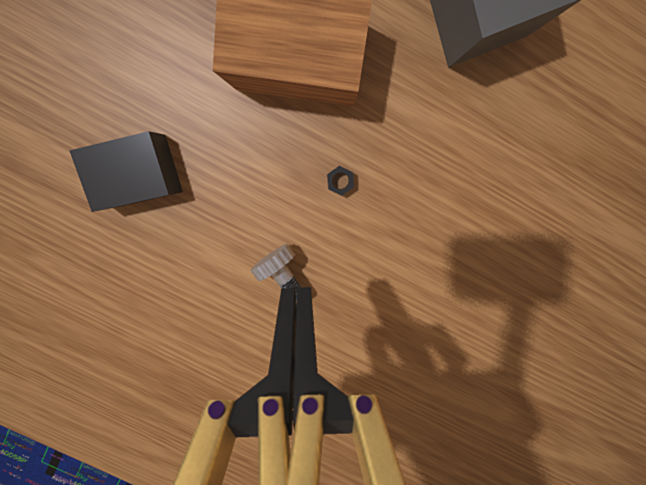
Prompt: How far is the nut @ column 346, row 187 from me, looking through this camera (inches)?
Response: 8.2

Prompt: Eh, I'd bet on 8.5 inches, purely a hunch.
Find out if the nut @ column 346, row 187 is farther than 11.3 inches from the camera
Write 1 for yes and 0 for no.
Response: 0

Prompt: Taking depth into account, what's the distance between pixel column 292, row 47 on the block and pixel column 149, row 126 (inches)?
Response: 4.3

